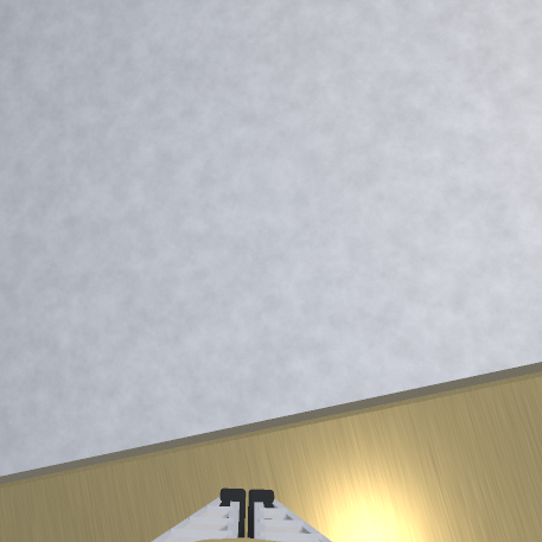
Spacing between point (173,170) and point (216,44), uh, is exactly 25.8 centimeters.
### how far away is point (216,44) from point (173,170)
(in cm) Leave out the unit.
25.8

